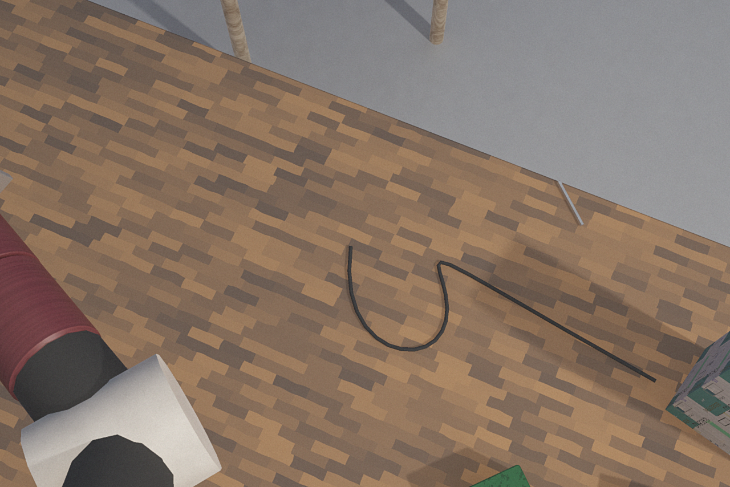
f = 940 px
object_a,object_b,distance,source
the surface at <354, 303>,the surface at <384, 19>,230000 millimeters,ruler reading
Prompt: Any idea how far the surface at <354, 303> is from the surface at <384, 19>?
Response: I think there's been a mix-up: it looks like 1135 millimeters, not 230000 millimeters.

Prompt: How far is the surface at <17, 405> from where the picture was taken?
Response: 835 millimeters

